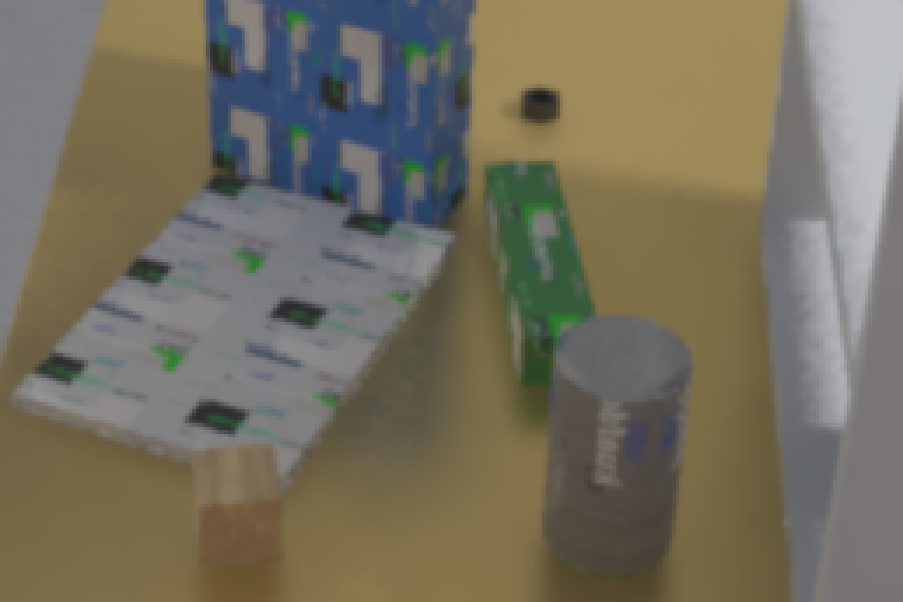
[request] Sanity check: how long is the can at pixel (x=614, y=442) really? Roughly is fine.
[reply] 13 cm
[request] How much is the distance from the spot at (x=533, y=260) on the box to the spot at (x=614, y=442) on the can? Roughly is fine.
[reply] 24 cm
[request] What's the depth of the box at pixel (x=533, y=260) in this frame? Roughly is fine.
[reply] 118 cm
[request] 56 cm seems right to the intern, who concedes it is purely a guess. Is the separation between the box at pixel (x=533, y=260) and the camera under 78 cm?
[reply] nope
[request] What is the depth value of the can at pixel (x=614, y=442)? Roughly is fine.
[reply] 95 cm
